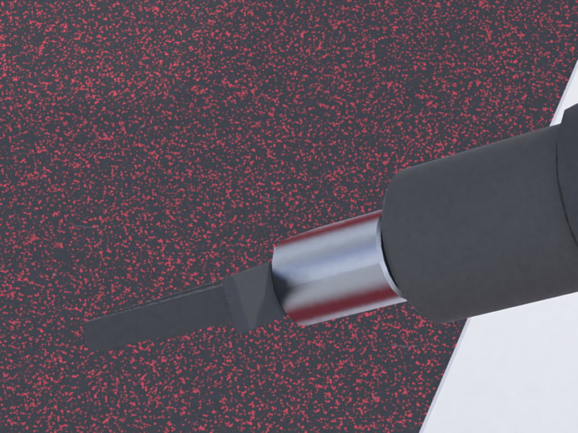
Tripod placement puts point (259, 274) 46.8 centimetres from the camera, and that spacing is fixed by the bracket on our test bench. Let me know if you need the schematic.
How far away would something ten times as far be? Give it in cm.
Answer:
That comes to 468 centimetres.
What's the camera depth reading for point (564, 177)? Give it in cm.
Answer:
42.3 centimetres.
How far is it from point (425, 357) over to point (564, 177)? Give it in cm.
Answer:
Straight line: 74 centimetres.
